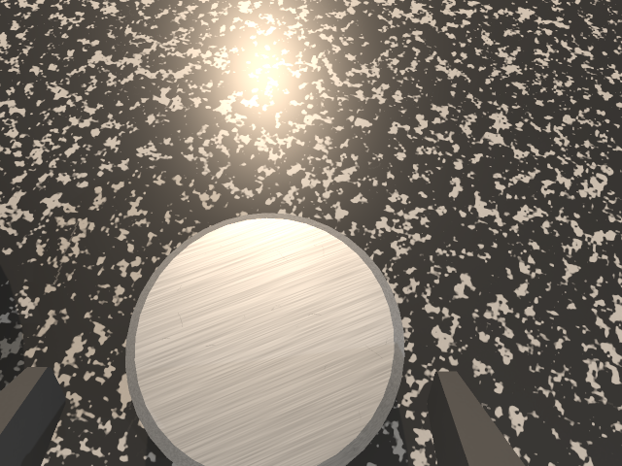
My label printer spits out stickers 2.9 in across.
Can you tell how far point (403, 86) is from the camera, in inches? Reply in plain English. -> Somewhere near 8.8 in.
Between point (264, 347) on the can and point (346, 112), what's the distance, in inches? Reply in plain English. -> The distance is about 4.9 in.
